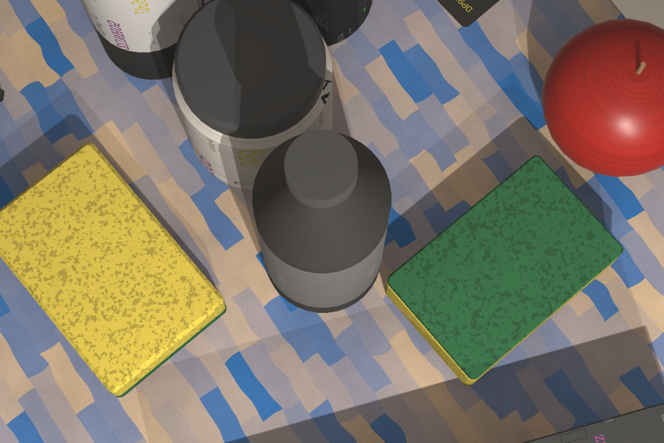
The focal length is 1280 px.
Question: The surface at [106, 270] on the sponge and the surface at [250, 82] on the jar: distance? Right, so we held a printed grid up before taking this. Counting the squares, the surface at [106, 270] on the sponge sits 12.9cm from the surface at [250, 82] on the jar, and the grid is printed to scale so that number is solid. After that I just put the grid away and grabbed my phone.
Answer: 12.9cm

